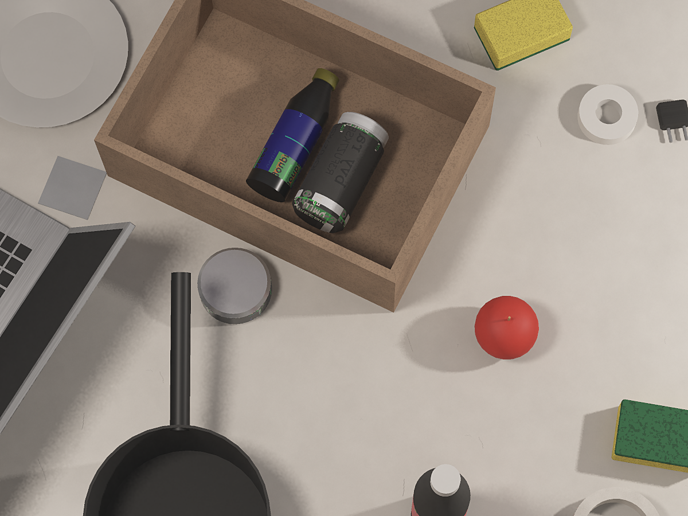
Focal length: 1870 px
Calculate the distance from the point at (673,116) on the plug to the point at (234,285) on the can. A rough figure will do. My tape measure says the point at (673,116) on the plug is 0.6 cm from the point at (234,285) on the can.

It looks closer to 0.6 m, so I'd double-check that 0.6 cm.

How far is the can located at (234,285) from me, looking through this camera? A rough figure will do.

2.1 m

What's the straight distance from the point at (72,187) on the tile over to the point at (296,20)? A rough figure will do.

0.3 m

